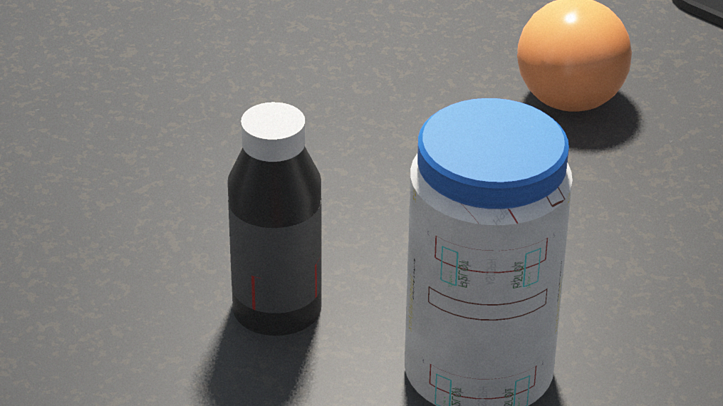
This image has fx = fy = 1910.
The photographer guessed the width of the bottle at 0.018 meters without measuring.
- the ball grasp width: 0.064 meters.
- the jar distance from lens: 0.842 meters.
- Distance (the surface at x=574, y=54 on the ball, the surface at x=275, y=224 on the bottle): 0.241 meters.
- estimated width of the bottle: 0.044 meters.
